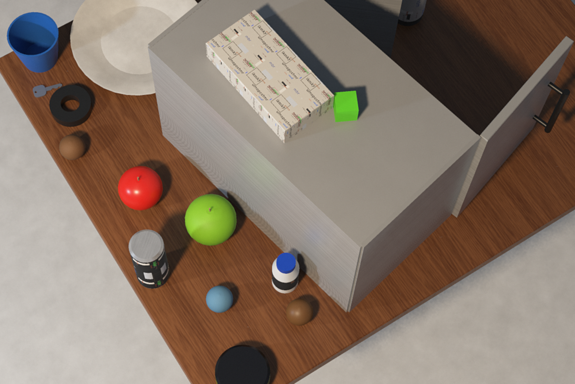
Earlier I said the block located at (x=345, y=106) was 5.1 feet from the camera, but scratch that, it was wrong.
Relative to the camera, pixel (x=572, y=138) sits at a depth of 6.8 feet.
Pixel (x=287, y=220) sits 6.1 feet from the camera.
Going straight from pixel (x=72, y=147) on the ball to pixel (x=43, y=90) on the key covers 0.5 feet.
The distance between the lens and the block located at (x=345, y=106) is 5.6 feet.
